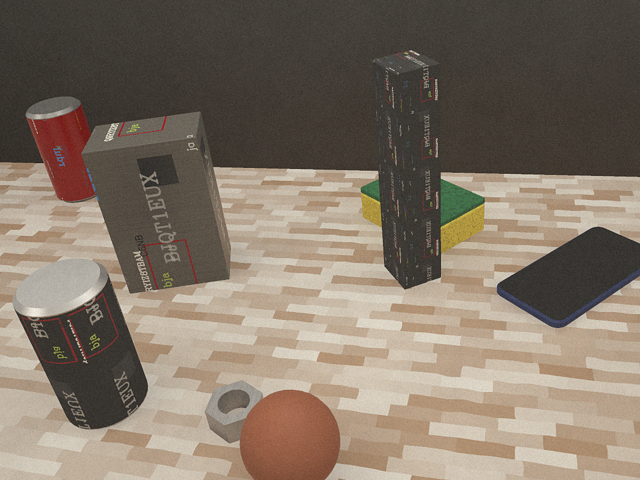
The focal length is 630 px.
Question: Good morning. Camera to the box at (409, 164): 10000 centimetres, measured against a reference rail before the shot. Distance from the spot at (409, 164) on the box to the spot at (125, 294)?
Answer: Roughly 31.5 centimetres

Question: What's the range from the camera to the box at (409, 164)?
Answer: That 10000 centimetres doesn't fit this picture. I'd estimate 52.2 centimetres.

